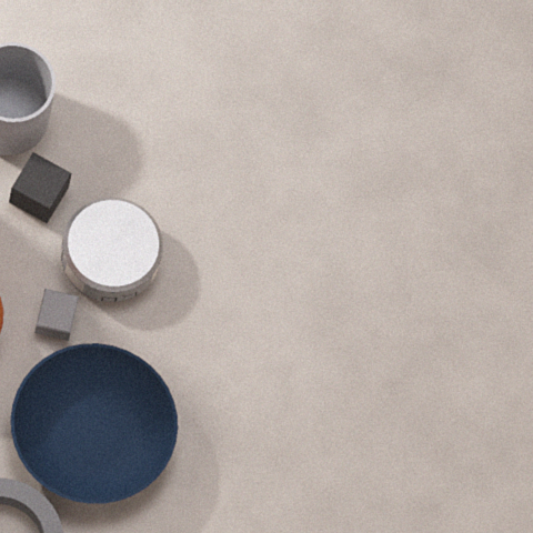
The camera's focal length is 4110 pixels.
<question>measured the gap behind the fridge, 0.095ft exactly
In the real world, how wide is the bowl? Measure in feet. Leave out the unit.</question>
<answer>0.5</answer>
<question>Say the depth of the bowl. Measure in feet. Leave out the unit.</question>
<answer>11.4</answer>
